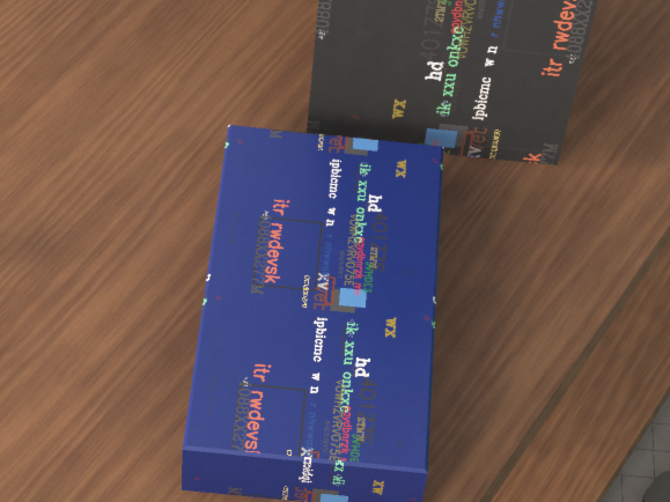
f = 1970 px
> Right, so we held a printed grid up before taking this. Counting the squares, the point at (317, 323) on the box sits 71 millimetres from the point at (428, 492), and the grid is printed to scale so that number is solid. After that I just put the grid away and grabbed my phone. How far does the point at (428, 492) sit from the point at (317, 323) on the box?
71 millimetres
